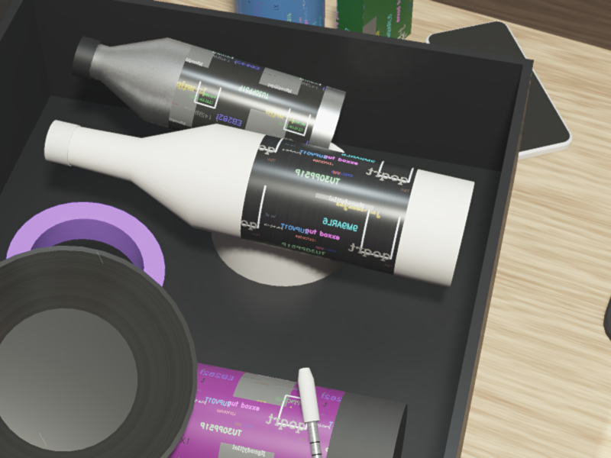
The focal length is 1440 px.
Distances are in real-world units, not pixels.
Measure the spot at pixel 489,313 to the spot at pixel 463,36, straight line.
Roughly 29.6cm

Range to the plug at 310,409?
Roughly 88.3cm

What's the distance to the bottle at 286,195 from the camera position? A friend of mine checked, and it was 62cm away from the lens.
62cm

